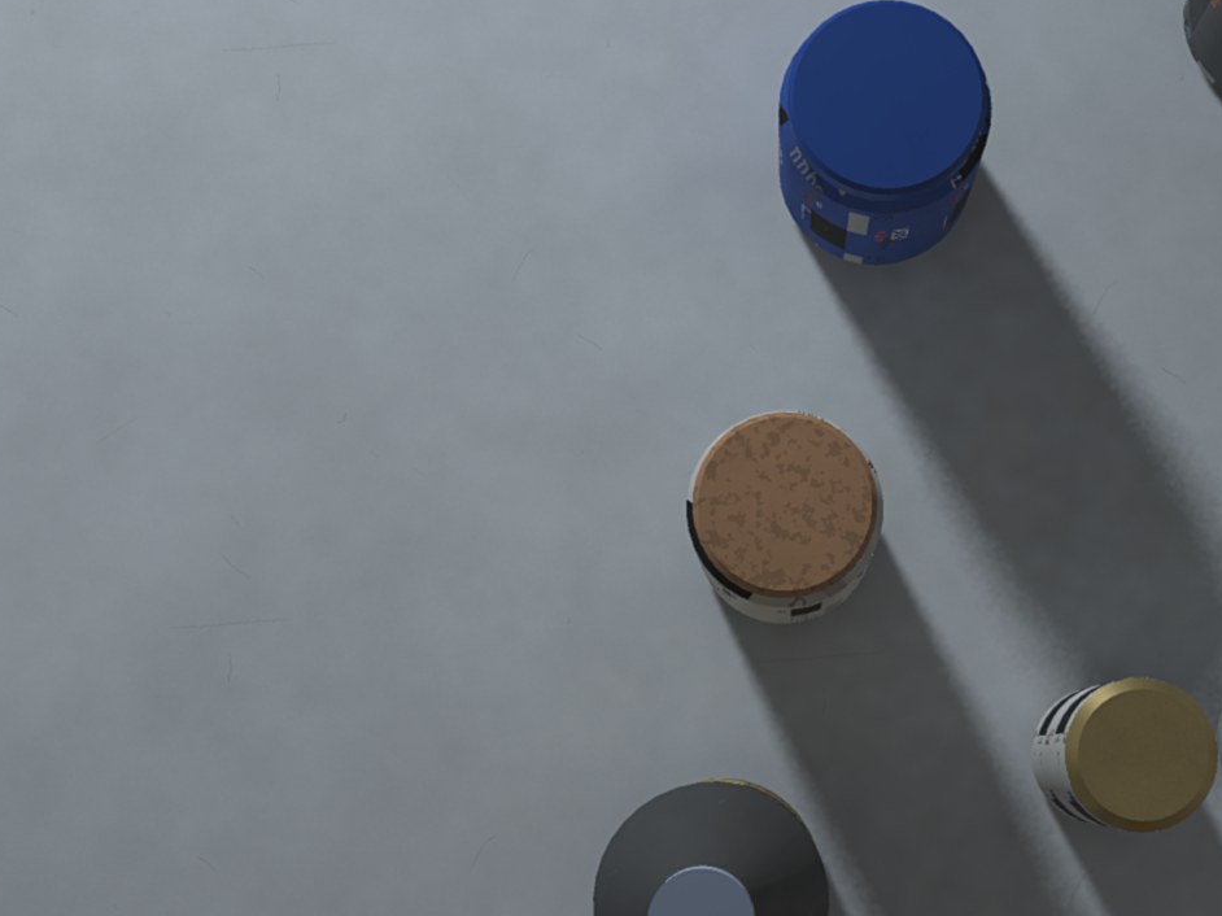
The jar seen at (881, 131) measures 8 cm across.
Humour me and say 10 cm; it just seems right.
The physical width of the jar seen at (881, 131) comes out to 8 cm.
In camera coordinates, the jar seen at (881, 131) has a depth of 96 cm.
